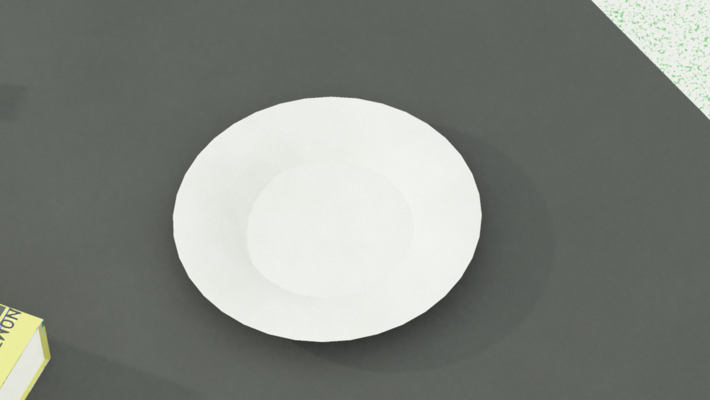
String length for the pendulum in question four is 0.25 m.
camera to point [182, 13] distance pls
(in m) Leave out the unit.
1.56
